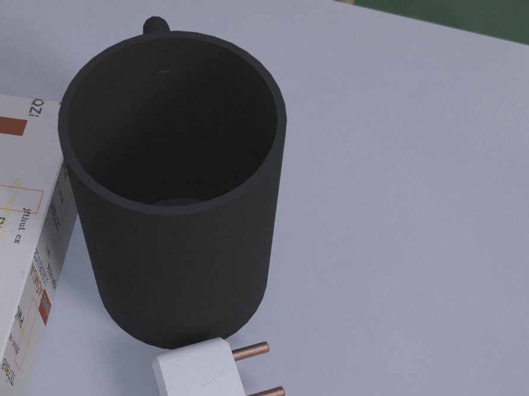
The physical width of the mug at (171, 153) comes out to 70 millimetres.
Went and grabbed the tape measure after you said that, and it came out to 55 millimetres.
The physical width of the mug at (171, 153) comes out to 55 millimetres.
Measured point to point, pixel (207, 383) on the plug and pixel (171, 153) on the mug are 75 millimetres apart.
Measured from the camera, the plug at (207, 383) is 252 millimetres away.
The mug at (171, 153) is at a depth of 278 millimetres.
